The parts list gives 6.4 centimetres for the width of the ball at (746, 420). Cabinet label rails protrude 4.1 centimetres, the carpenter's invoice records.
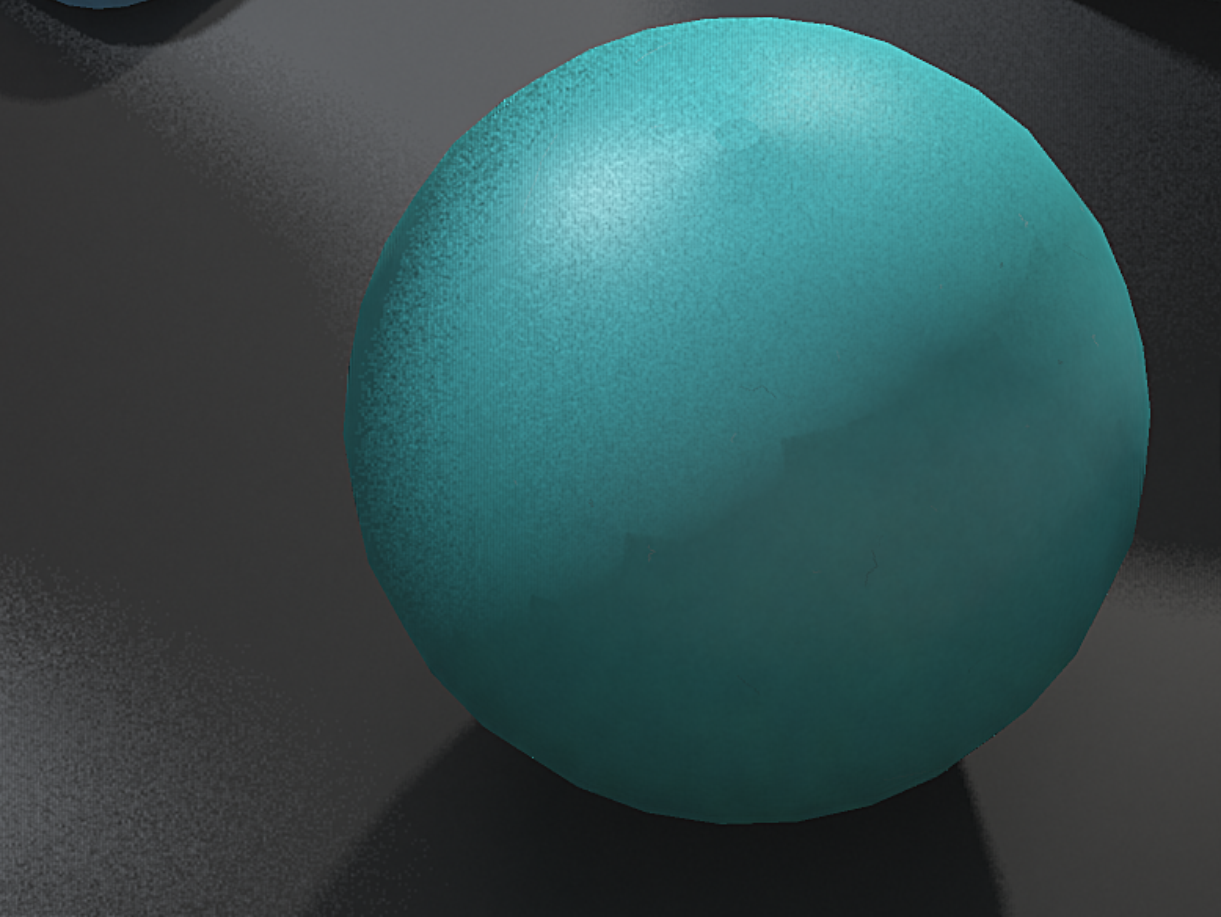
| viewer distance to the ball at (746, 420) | 27.3 centimetres. |
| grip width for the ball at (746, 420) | 6.4 centimetres. |
